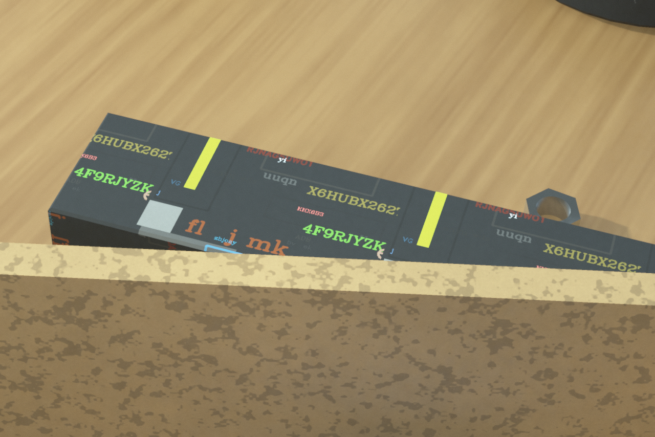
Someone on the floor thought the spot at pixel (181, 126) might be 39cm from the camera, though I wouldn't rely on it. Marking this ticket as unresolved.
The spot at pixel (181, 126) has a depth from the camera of 50cm.
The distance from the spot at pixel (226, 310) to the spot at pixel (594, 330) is 9cm.
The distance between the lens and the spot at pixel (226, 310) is 36cm.
